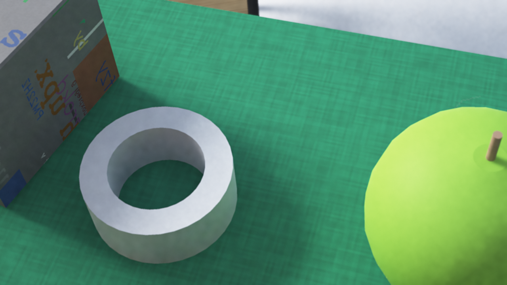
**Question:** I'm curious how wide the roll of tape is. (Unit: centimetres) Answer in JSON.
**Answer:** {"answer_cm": 4.8}

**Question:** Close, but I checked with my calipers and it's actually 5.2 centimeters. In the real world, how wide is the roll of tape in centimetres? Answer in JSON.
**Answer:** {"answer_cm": 5.2}

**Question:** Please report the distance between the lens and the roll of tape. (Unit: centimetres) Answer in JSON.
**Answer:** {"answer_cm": 30.1}

